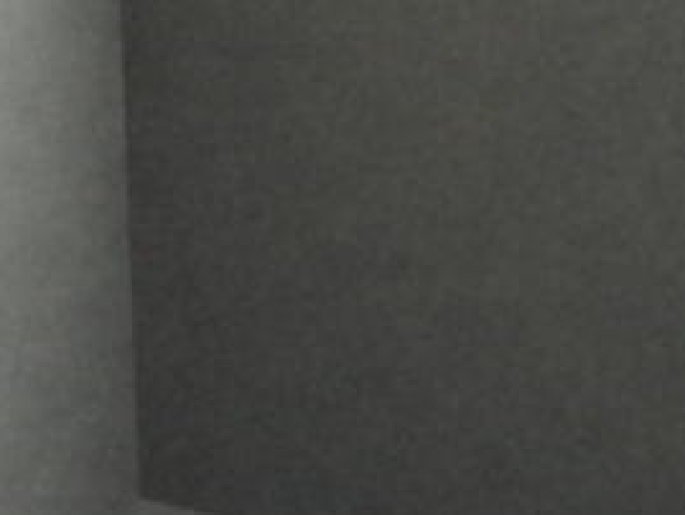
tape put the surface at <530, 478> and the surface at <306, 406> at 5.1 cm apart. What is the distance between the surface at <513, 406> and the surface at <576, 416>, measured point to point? 1.4 cm
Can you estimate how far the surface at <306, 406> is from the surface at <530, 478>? 5.1 cm
